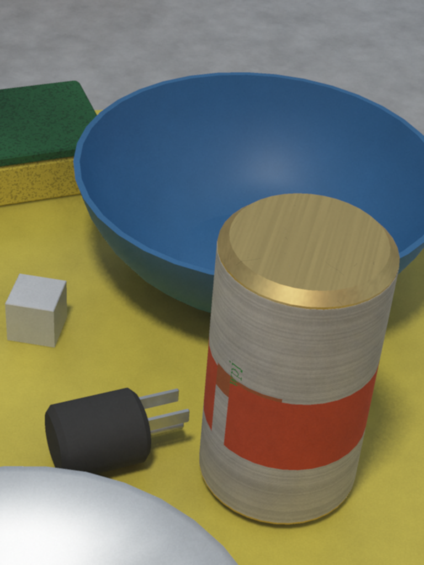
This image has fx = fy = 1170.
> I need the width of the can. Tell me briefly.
Around 2.5 inches, I'd say.
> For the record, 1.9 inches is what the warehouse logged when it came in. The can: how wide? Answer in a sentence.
No need to estimate: it's 1.9 inches.
